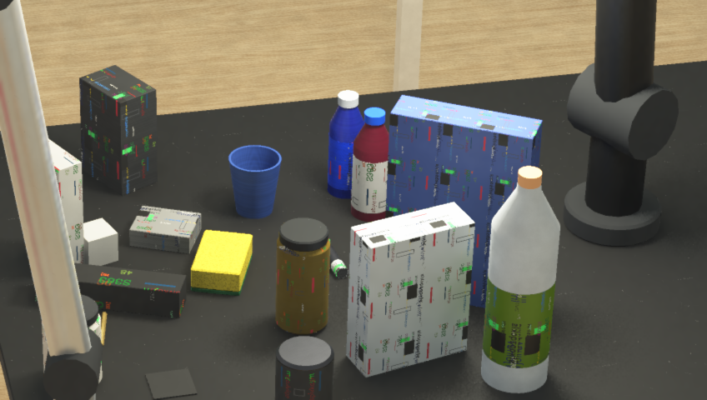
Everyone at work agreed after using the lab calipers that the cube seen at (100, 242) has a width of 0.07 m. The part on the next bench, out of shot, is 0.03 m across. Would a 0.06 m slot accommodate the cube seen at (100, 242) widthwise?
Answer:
No
